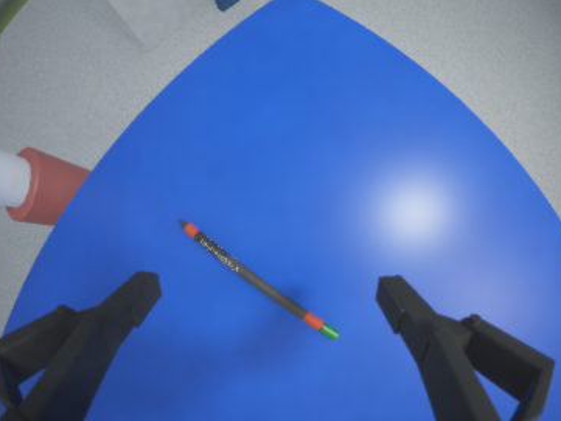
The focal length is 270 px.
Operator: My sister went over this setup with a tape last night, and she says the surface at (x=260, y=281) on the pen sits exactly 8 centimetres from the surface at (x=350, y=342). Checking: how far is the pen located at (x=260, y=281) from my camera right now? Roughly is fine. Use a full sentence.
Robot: The camera sees the pen located at (x=260, y=281) at a depth of 18 centimetres.
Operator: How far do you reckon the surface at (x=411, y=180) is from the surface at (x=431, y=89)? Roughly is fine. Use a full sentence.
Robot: The distance from the surface at (x=411, y=180) to the surface at (x=431, y=89) is 9 centimetres.
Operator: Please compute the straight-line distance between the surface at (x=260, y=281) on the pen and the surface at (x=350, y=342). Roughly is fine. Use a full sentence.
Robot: Between the surface at (x=260, y=281) on the pen and the surface at (x=350, y=342), the distance is 8 centimetres.
